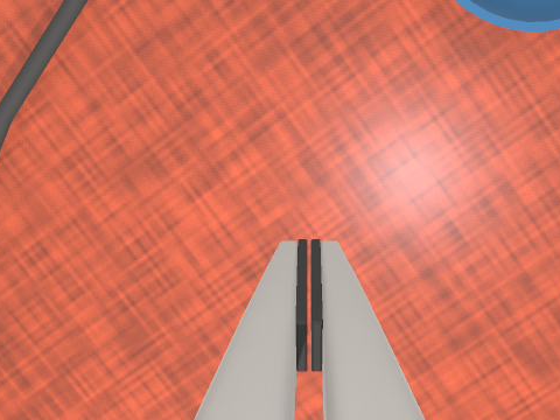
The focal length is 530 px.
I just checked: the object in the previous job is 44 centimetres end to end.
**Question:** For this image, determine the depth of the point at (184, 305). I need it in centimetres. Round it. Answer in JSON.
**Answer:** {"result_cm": 21}

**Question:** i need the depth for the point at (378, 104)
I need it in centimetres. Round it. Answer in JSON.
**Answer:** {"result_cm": 19}

